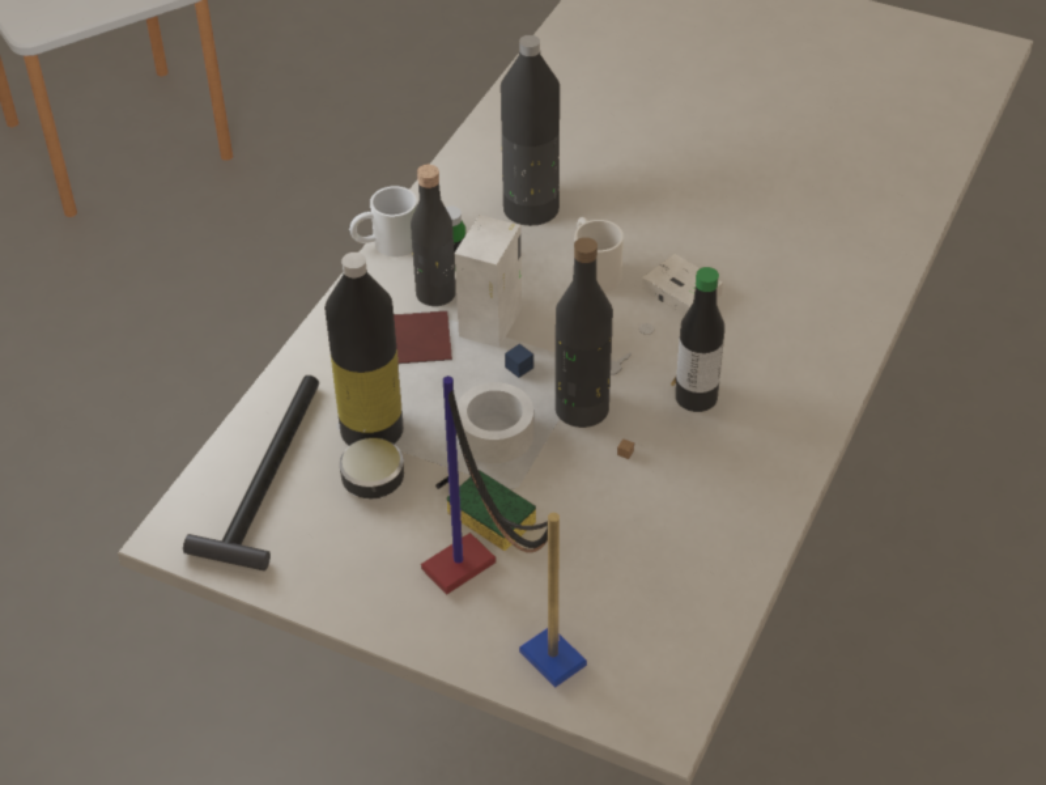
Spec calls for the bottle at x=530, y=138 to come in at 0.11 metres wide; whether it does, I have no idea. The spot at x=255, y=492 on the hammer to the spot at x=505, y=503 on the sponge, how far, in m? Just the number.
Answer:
0.33
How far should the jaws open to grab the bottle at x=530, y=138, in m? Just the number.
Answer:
0.09
